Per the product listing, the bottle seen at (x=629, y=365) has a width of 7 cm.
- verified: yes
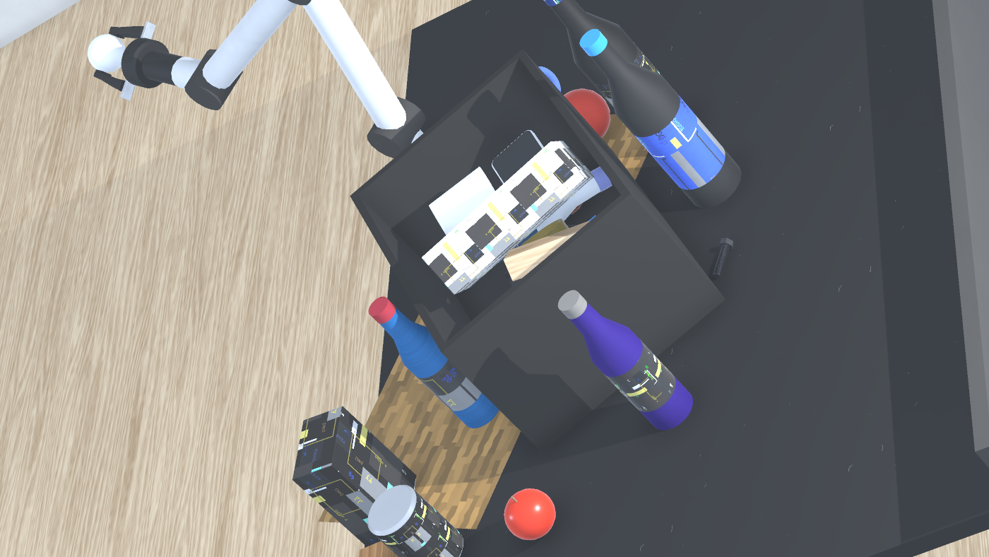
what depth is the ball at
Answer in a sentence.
It's 505 cm away.

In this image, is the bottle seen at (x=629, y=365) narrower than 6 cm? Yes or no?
No.

